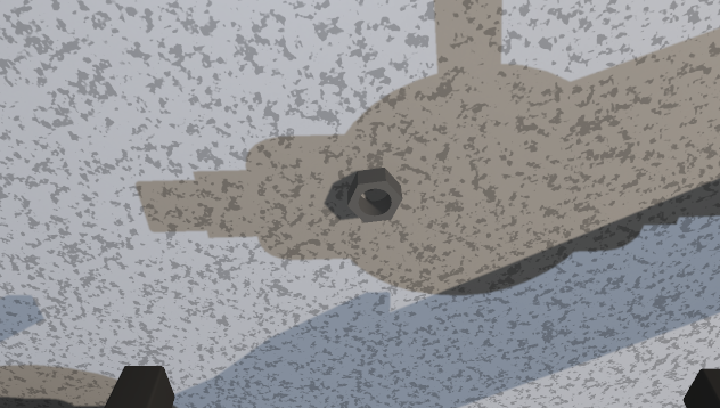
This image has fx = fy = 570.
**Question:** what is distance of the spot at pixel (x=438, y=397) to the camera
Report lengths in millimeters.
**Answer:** approx. 217 mm

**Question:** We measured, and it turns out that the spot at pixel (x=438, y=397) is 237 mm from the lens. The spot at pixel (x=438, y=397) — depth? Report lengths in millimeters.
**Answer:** 237 mm

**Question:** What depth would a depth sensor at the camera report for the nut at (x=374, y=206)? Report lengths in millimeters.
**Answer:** approx. 174 mm

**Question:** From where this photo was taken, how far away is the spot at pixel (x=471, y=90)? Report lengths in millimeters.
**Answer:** approx. 155 mm

